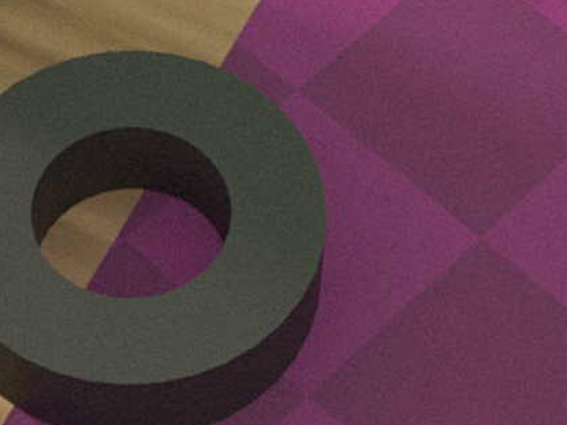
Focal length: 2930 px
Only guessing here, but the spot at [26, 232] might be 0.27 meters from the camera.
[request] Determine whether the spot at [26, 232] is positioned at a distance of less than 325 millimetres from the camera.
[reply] No.
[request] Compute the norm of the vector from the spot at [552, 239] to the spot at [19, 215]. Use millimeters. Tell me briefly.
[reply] Roughly 90 millimetres in a straight line.
